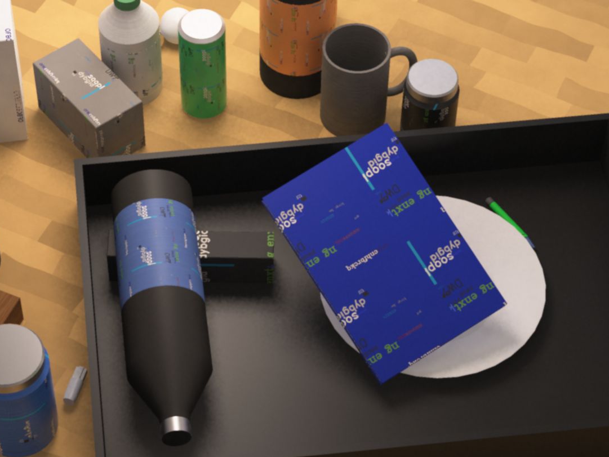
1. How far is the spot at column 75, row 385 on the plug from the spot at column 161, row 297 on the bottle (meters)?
0.13
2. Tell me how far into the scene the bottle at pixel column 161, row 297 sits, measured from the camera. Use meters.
1.96
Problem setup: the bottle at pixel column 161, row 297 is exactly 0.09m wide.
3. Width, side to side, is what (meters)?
0.09
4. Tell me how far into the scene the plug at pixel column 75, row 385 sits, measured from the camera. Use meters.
2.07
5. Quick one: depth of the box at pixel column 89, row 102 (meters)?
2.23
